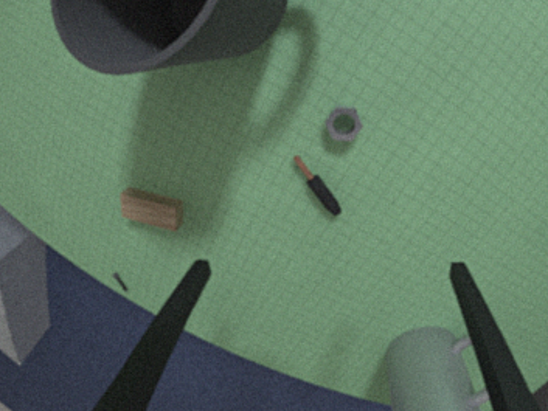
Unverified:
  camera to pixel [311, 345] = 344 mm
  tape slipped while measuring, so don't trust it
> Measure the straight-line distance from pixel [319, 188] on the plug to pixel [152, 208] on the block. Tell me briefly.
I get 119 mm.
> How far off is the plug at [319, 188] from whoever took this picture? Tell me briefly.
That's 211 mm.
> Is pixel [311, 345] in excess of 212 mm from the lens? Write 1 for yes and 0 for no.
1
